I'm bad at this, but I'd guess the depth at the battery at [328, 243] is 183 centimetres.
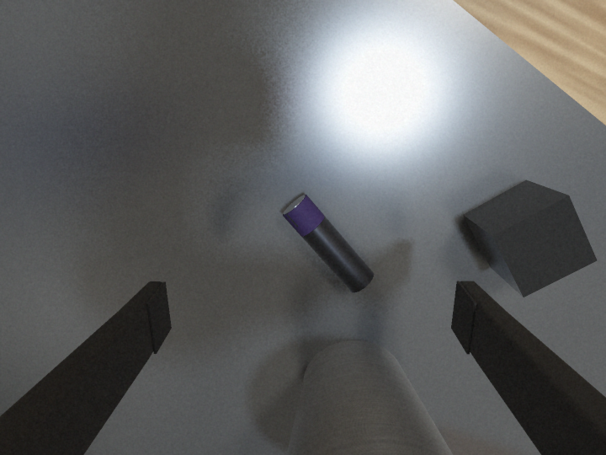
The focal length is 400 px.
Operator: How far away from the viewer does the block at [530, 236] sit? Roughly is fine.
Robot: 16 centimetres
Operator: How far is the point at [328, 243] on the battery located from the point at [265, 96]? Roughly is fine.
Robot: 7 centimetres
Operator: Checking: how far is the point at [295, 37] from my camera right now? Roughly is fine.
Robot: 17 centimetres
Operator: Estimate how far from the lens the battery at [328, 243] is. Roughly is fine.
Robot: 18 centimetres
